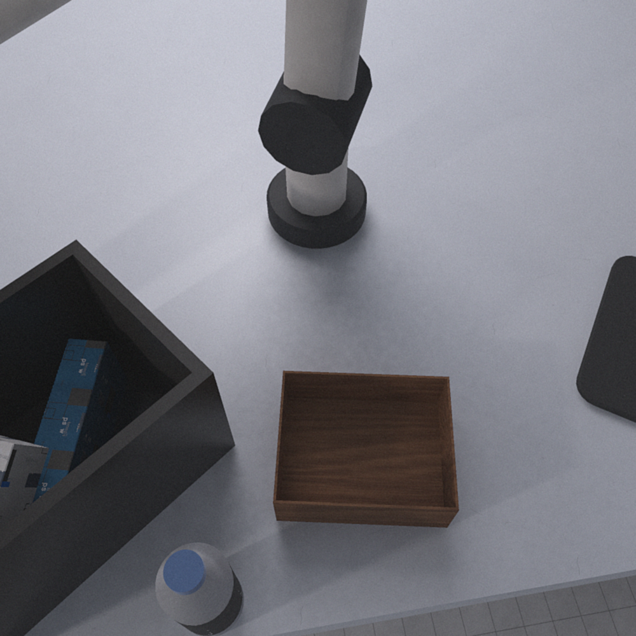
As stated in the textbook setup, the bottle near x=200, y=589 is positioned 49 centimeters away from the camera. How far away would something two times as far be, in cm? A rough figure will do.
98
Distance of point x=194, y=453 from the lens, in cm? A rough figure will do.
62
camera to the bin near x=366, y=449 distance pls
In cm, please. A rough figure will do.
68
